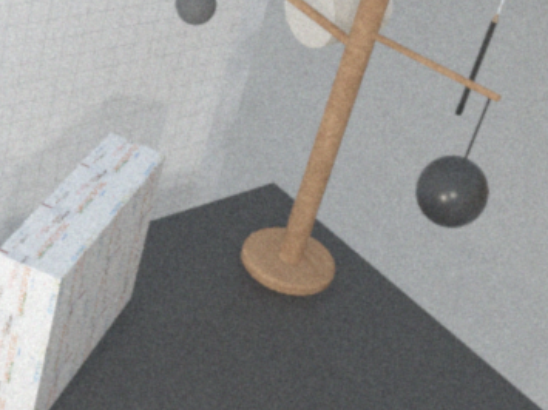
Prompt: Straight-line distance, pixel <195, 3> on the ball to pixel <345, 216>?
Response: 1545mm

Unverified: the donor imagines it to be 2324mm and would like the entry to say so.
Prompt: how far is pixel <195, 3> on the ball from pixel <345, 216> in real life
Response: 1545mm

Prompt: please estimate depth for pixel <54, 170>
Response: 1359mm

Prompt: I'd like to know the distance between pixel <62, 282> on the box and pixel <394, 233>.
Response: 1776mm

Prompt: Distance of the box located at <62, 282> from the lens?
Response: 936mm

